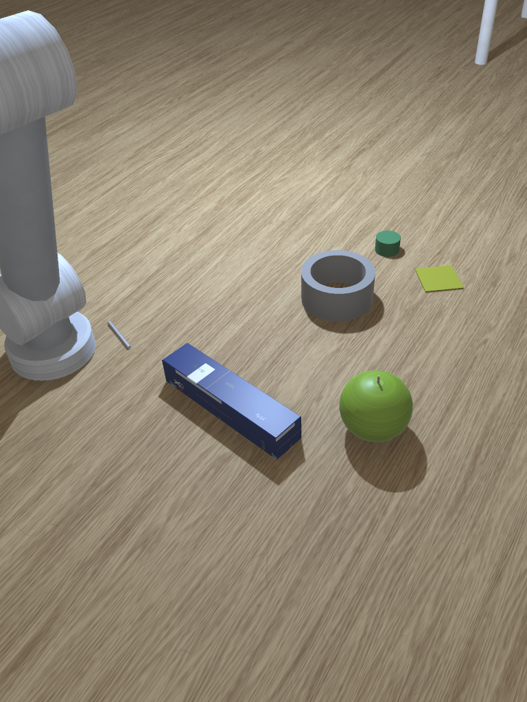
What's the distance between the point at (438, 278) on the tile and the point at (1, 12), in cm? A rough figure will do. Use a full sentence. Between the point at (438, 278) on the tile and the point at (1, 12), the distance is 179 cm.
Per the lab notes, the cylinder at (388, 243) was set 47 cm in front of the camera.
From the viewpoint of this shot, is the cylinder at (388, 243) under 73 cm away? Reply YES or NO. YES
